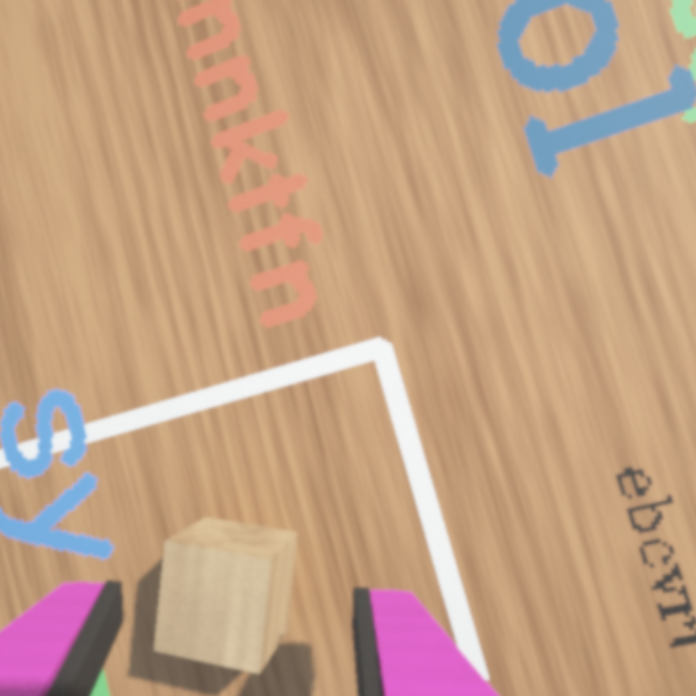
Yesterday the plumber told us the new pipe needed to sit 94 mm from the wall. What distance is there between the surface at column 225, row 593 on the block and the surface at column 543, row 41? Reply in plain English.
About 106 mm.
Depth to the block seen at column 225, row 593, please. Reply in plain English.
I'd estimate 106 mm.
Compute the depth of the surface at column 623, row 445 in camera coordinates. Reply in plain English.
115 mm or so.
